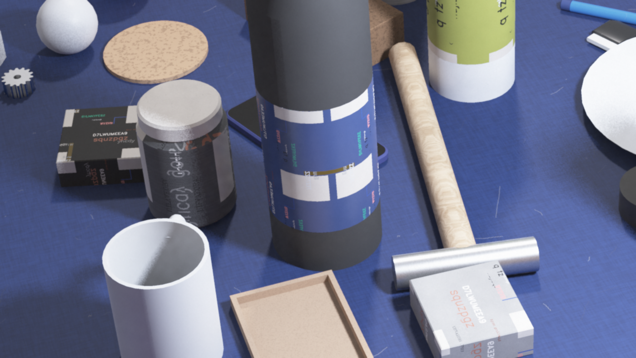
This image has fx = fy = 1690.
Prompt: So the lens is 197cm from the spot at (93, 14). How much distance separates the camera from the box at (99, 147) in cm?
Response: 179.1

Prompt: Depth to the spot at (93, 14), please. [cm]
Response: 197

